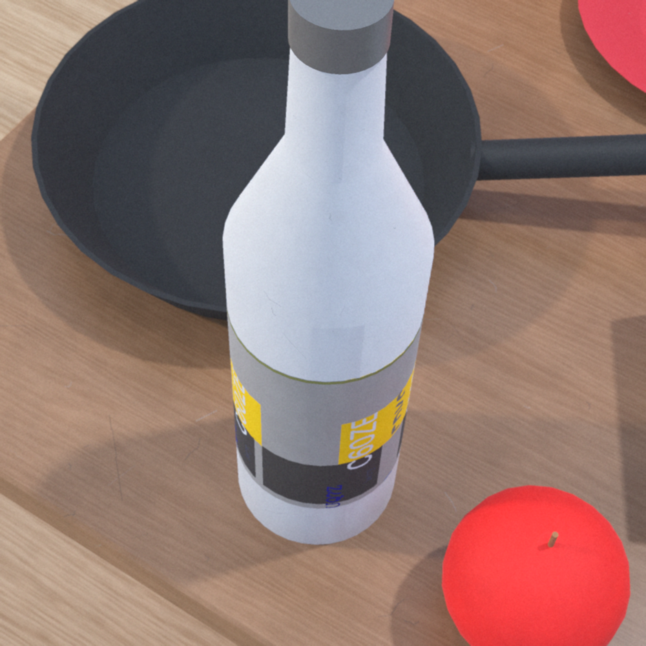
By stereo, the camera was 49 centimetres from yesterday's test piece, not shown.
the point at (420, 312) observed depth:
45.7 centimetres.
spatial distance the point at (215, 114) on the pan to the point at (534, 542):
33.7 centimetres.
